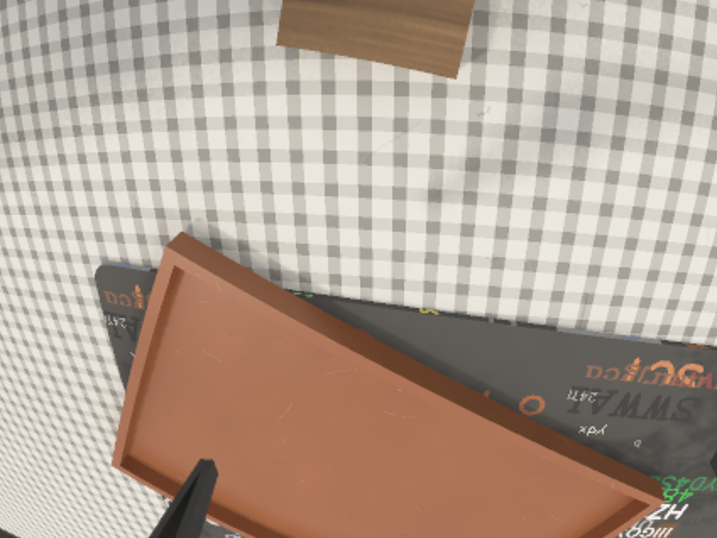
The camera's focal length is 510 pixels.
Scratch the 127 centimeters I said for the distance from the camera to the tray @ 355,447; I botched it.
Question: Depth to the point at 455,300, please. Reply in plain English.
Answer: Close to 16.1 centimeters.

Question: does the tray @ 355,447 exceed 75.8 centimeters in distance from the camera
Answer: No

